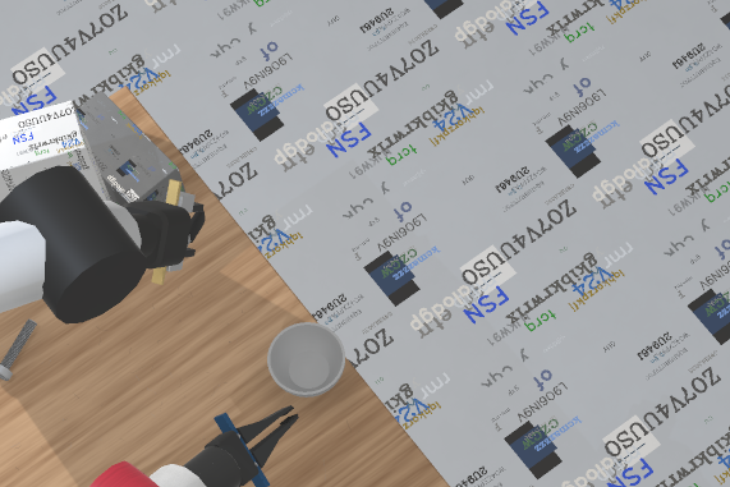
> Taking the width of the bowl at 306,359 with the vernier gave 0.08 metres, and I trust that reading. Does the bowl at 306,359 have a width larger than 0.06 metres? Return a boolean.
true
